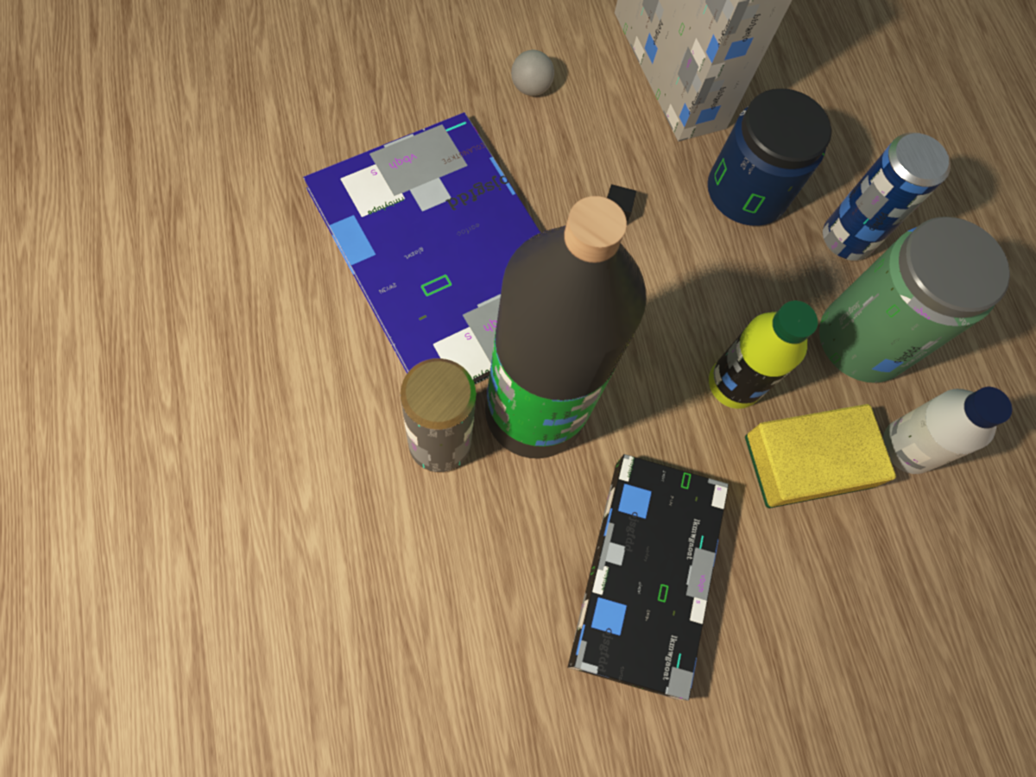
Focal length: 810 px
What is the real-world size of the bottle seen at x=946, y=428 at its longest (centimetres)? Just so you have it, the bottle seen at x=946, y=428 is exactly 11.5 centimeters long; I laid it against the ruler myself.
From what you told me, 11.5 centimeters.
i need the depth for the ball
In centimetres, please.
That's 78.1 centimeters.
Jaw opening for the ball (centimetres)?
4.1 centimeters
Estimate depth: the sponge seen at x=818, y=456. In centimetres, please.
67.2 centimeters.
